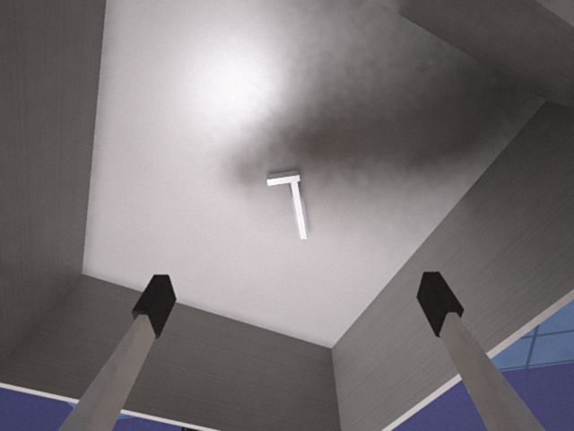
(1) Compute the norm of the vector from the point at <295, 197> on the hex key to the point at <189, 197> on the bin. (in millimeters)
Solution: 66
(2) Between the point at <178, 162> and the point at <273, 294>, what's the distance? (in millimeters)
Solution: 119
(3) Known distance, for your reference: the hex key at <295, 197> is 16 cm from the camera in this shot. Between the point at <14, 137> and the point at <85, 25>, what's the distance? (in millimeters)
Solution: 52
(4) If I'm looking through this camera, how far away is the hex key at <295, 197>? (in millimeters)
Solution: 160
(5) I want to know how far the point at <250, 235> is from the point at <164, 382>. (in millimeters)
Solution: 99
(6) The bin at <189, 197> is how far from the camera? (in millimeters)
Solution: 168
